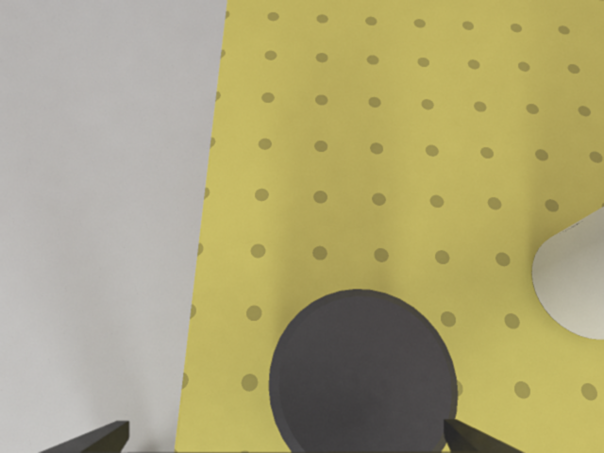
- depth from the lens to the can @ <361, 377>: 16.5 centimeters
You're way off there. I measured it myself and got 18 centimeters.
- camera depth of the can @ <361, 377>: 18 centimeters
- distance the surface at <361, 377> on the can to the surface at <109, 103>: 132.3 centimeters
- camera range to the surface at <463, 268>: 32.5 centimeters
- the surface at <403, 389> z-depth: 17.9 centimeters
